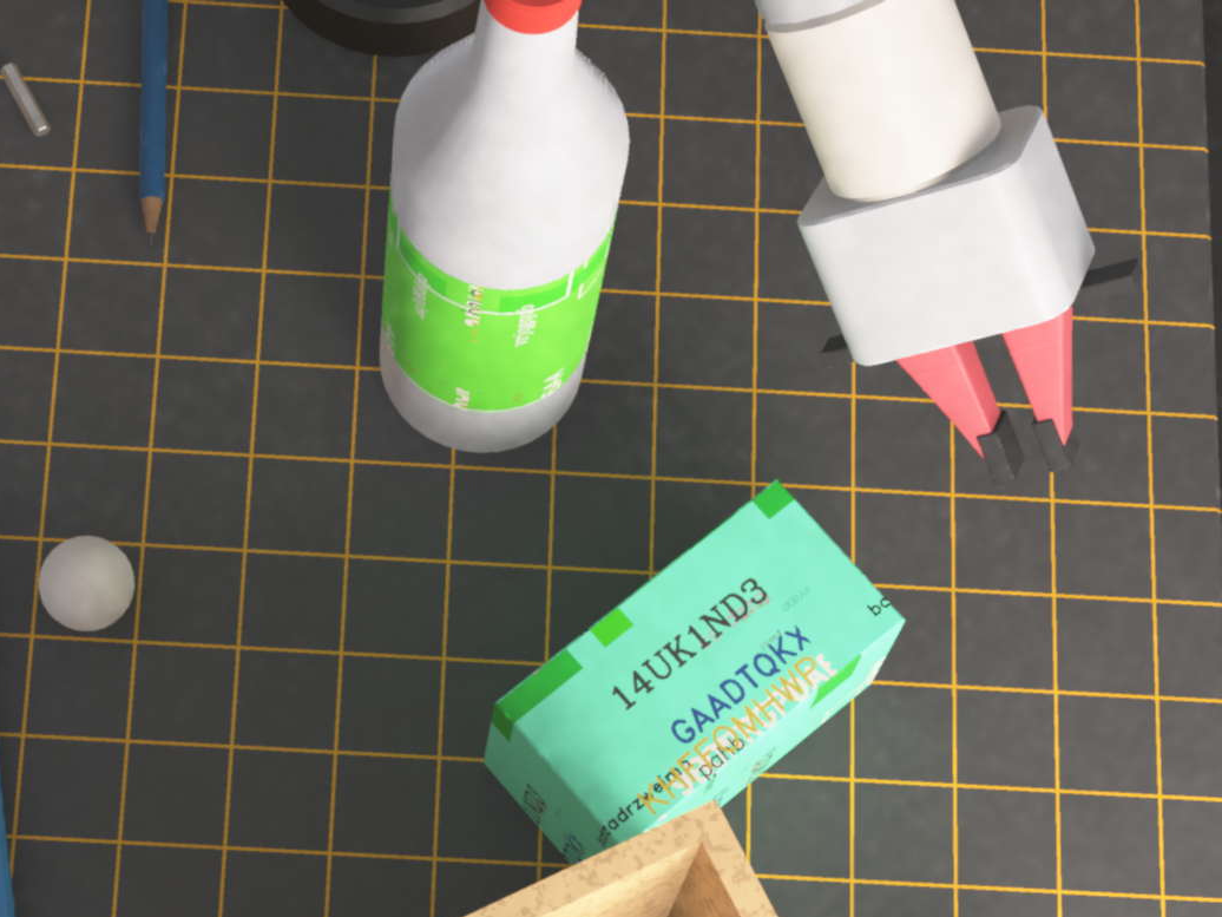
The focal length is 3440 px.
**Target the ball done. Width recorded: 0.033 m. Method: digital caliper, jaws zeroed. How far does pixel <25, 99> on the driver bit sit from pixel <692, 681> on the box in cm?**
35 cm

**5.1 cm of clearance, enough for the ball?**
yes

